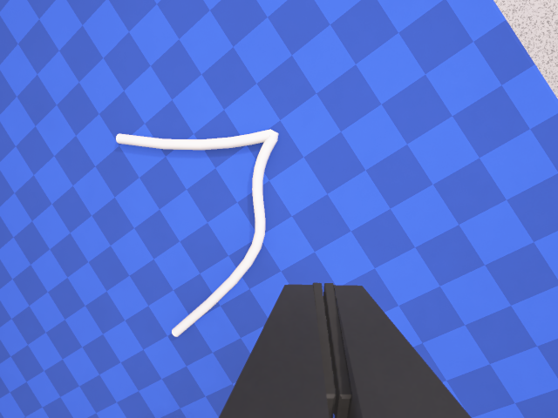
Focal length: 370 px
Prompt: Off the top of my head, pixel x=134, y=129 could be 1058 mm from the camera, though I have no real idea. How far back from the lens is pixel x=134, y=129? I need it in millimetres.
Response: Roughly 229 mm

